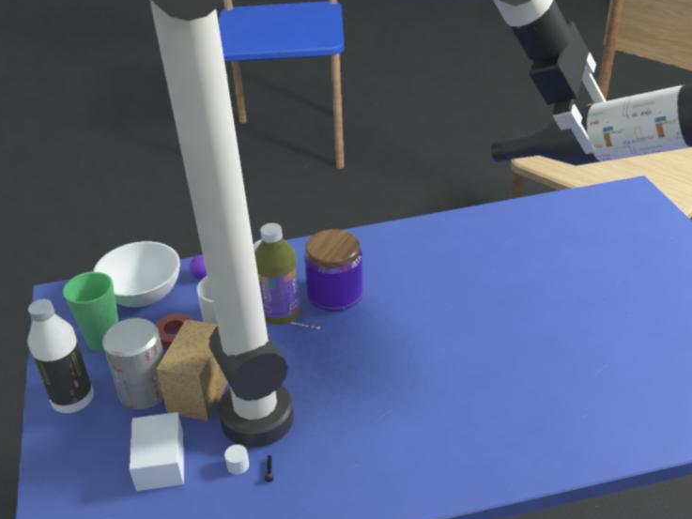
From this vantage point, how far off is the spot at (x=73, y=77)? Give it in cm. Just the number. 364.3
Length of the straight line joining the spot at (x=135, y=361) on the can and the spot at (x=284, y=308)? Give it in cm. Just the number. 25.6
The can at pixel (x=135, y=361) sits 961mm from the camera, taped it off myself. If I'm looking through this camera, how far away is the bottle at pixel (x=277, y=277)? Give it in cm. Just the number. 108.1
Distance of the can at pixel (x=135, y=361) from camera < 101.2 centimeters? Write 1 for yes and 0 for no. 1
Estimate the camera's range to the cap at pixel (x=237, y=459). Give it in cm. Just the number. 92.3
